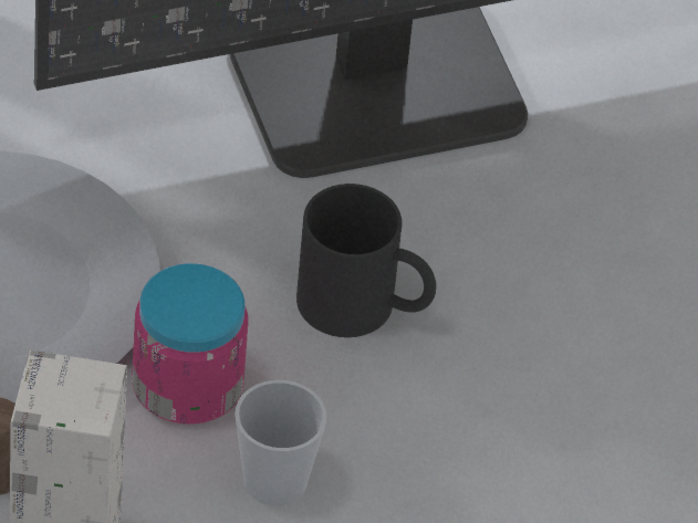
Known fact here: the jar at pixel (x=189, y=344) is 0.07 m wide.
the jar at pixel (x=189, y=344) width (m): 0.07
